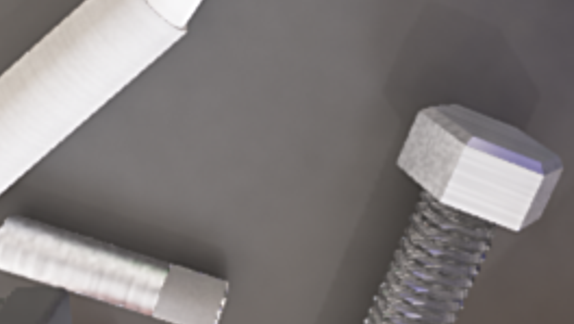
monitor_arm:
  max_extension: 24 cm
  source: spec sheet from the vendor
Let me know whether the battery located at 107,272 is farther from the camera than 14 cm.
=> Yes.
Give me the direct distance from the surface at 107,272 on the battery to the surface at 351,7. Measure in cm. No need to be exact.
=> Approx. 7 cm.
